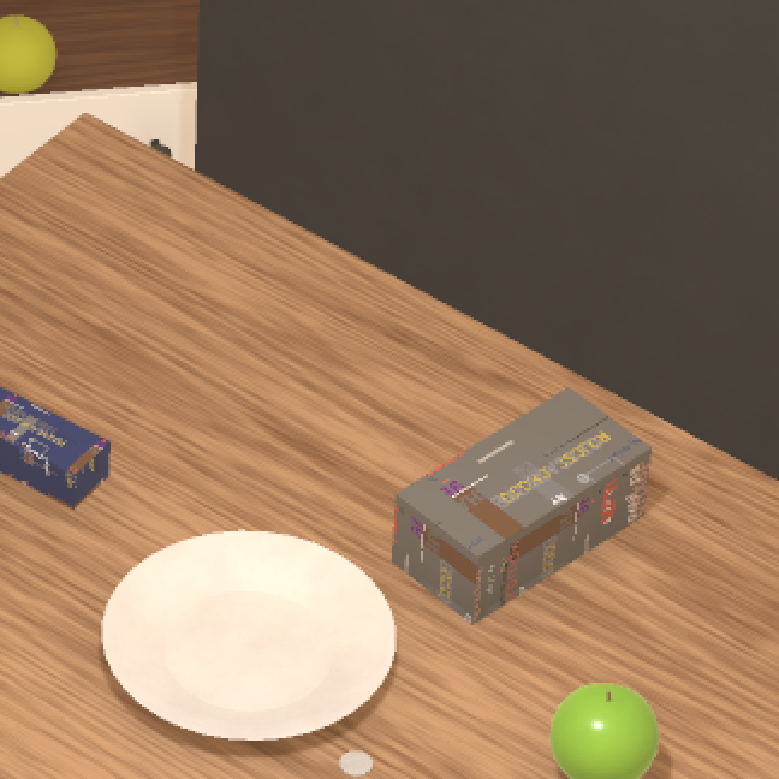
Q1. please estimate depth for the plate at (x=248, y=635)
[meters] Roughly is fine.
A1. 4.2

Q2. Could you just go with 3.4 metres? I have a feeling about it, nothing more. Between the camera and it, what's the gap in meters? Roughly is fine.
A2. 4.2

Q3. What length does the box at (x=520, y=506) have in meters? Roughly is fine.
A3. 0.2

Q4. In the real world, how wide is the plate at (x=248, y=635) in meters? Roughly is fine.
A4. 0.2

